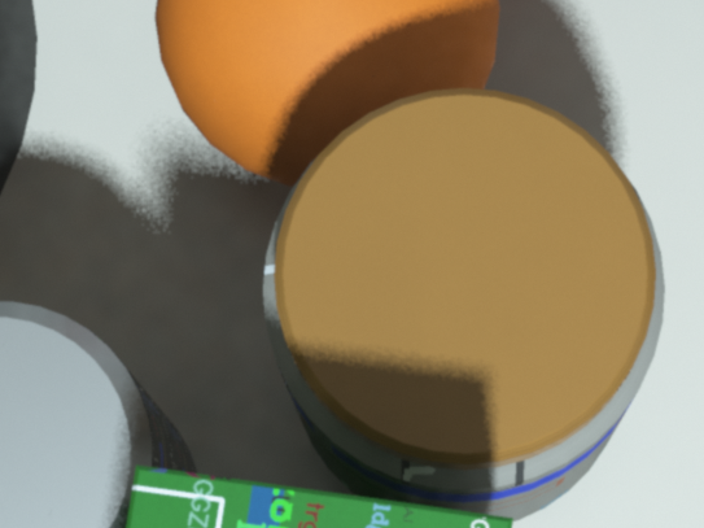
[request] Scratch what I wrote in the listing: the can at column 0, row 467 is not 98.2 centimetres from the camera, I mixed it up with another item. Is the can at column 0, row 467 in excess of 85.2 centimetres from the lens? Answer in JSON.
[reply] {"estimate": false}
